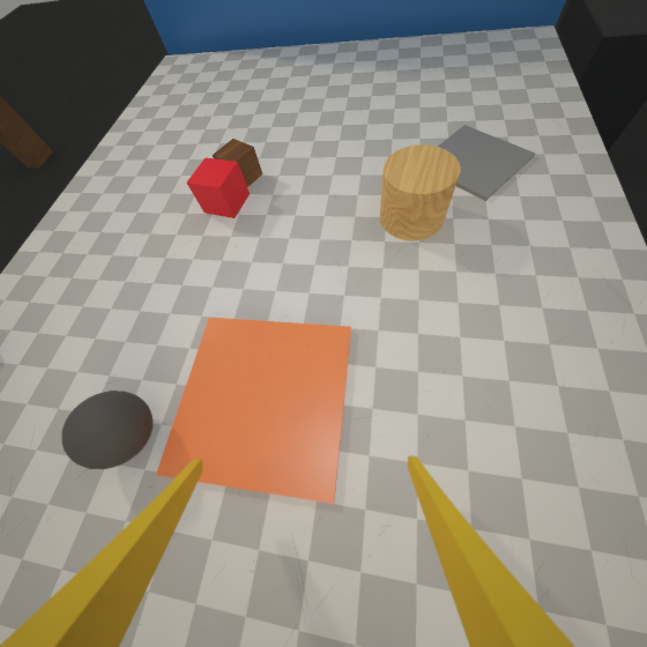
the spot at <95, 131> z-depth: 2086 mm
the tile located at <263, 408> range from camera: 186 mm
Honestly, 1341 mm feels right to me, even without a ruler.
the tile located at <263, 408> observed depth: 186 mm
